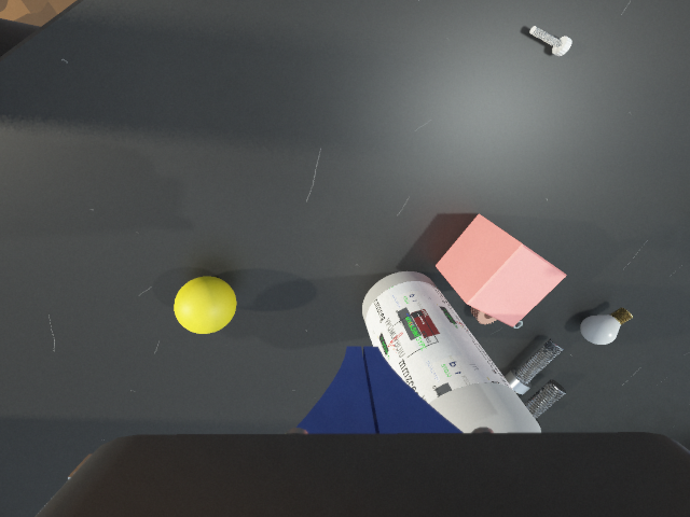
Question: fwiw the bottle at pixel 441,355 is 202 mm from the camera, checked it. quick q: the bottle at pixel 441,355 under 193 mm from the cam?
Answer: No.

